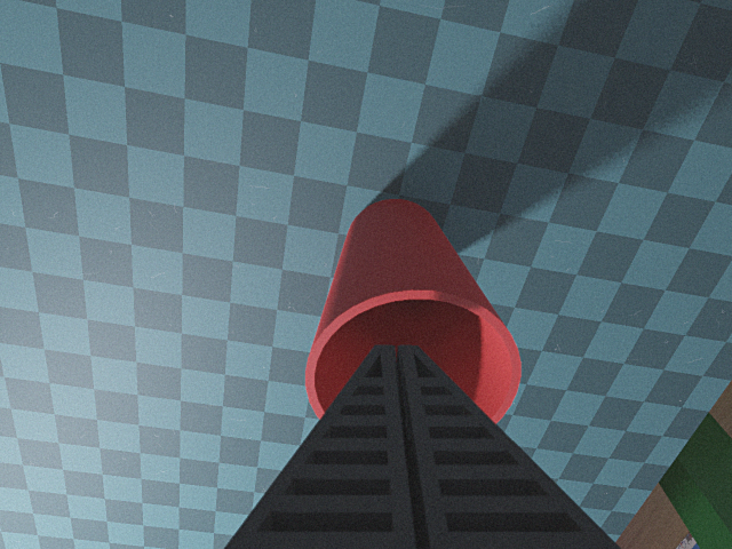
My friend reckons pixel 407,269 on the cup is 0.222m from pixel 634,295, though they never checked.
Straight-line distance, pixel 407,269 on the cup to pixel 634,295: 0.179m.
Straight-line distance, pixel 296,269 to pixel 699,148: 0.208m.
